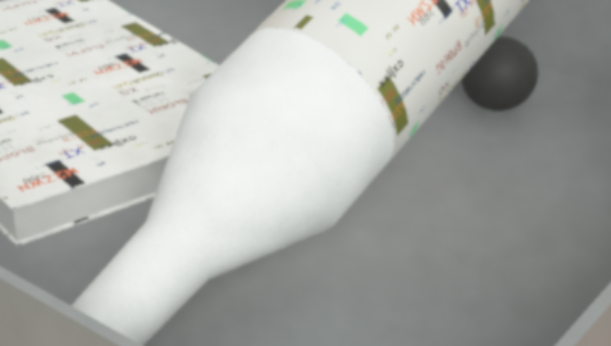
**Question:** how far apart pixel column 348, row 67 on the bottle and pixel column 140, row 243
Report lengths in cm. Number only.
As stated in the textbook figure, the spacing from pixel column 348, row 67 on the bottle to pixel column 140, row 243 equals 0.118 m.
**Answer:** 11.8

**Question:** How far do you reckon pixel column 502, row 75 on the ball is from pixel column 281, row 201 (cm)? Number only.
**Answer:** 24.8

